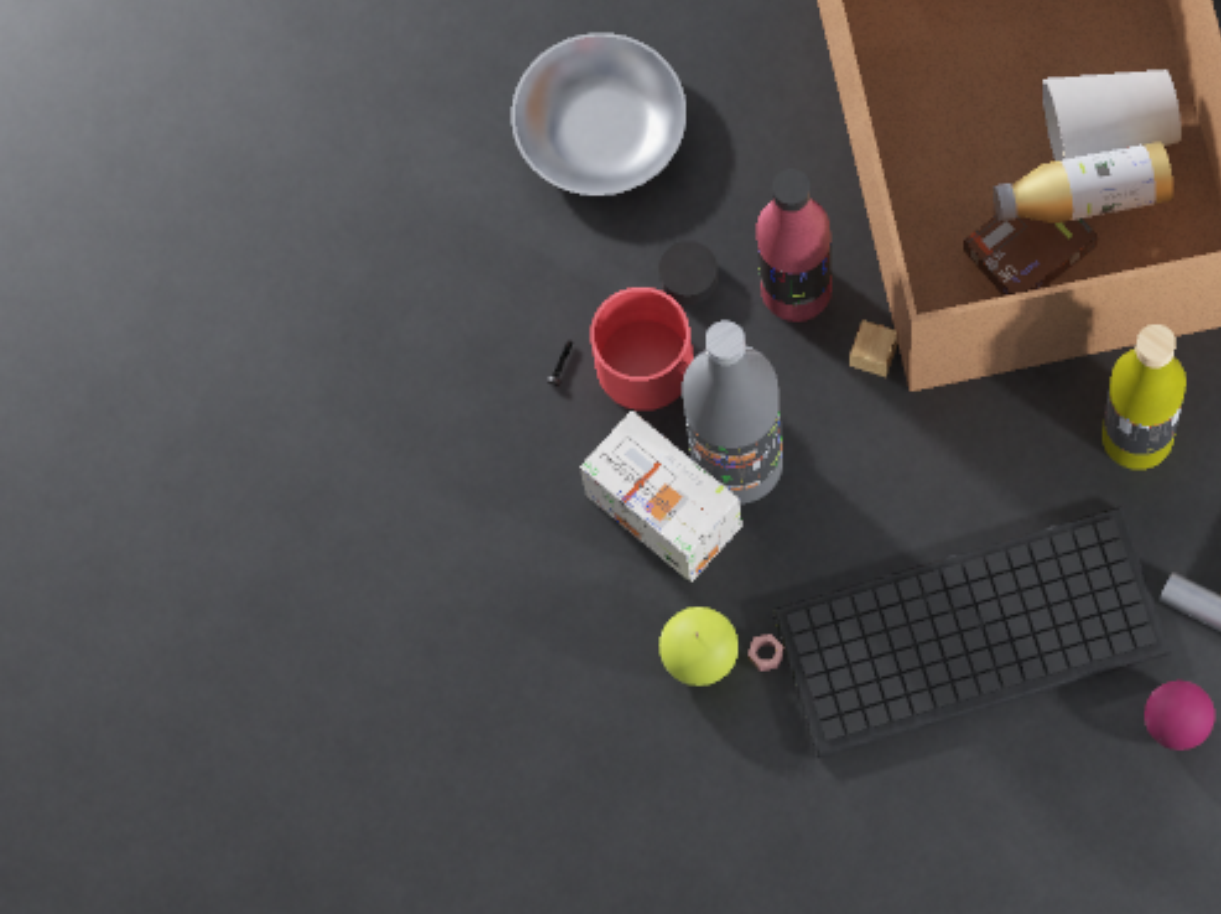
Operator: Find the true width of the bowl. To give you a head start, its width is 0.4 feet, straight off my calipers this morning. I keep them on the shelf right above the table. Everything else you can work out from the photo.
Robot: 0.4 feet
